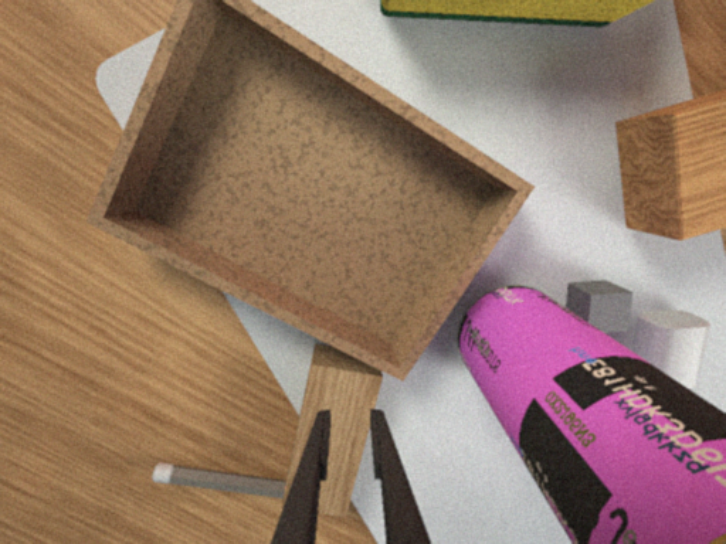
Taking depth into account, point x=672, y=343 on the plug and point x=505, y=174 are 0.12 metres apart.
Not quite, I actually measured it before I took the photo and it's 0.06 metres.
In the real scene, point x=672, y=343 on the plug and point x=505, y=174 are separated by 0.06 metres, point to point.
